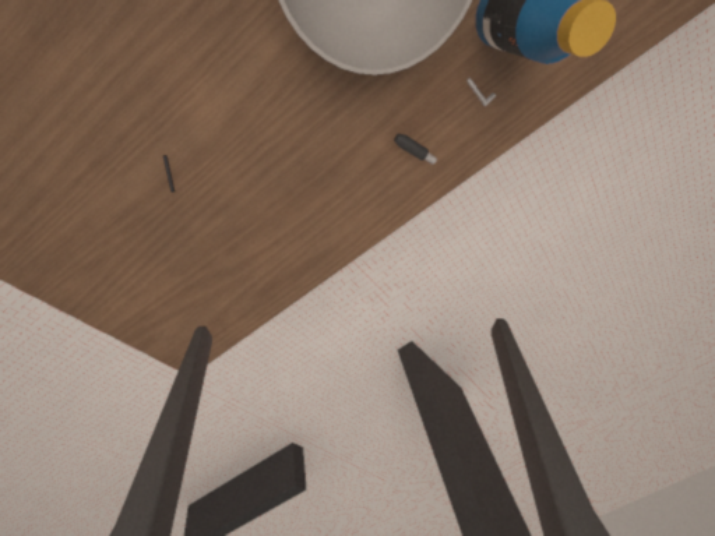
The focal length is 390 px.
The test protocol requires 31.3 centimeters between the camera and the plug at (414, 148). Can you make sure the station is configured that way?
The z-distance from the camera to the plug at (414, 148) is 37.8 centimeters.
